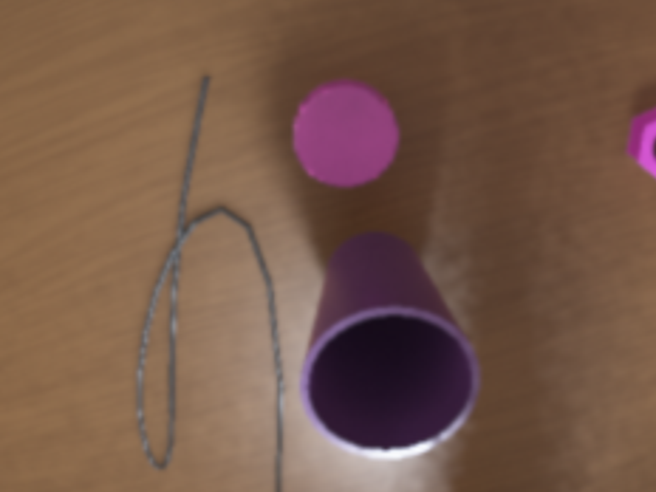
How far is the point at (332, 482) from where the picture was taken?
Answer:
17 in.
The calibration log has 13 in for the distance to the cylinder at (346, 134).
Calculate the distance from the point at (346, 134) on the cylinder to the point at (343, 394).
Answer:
5 in.
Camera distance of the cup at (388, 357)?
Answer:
14 in.
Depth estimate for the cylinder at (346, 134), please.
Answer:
13 in.
